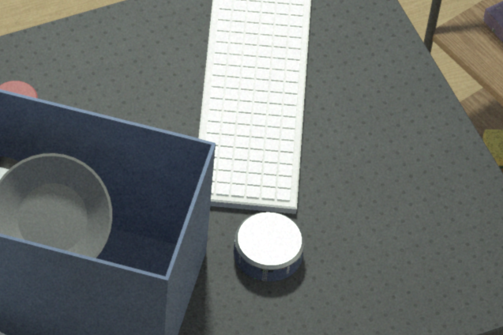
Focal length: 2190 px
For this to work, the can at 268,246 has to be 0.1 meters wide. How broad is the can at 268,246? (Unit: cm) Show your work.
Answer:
Depth ≈ 266.0 cm
Opposite edges: (234, 243), (302, 250)
Span in the image = √((302 - 234)² + (250 - 243)²) = 68 px
Physical span = depth × span in the image / focal length = 266.0 × 68 / 2190 = 8.3 cm
